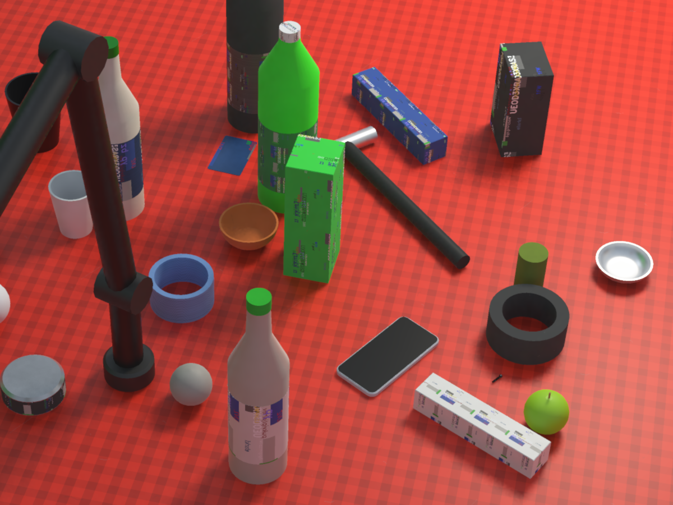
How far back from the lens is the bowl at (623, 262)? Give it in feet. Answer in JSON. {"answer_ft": 8}
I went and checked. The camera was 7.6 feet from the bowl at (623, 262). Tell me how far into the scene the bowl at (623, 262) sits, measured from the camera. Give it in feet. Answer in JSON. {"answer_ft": 7.6}
